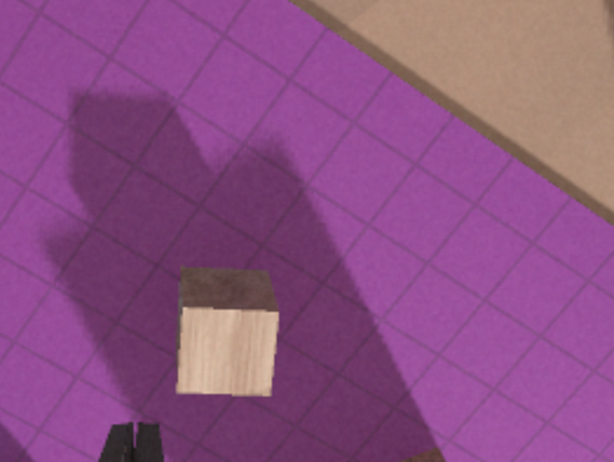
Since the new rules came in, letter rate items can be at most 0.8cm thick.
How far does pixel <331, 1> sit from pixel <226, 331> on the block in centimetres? 9
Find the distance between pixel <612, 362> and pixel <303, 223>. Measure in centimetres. 10
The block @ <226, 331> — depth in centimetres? 22
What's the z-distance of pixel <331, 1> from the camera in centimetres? 22
